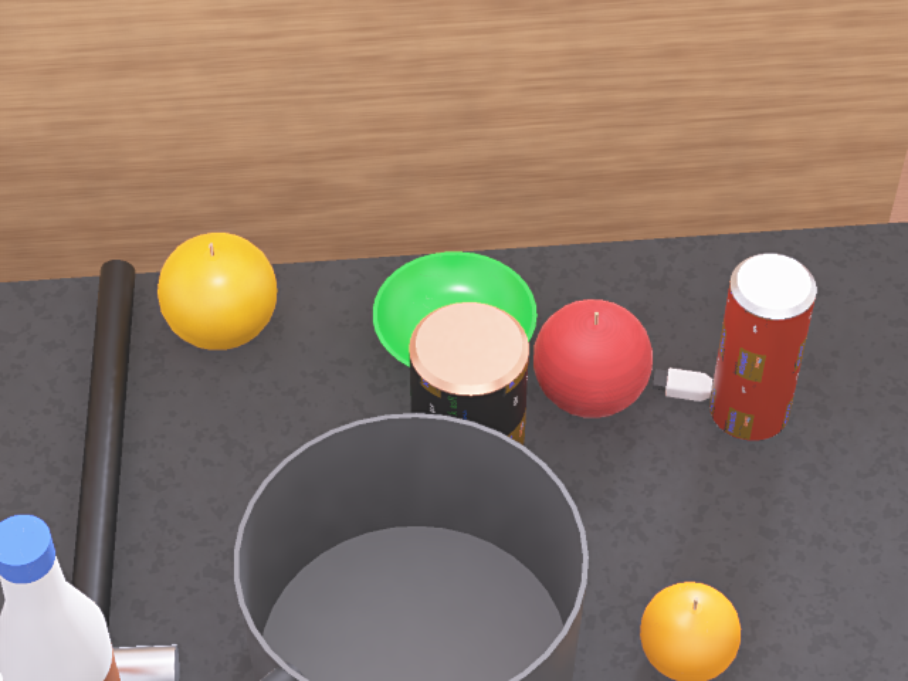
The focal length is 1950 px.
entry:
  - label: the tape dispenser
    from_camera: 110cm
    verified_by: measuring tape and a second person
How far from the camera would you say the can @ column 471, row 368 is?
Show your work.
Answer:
Physical size ≈ 7.1 cm
Edges: (411, 370), (527, 375)
Size in pixels = √((527 − 411)² + (375 − 370)²) = 116 px
Distance = focal length × physical size ÷ size in pixels = 1950 × 7.1 ÷ 116 = 119.4 cm
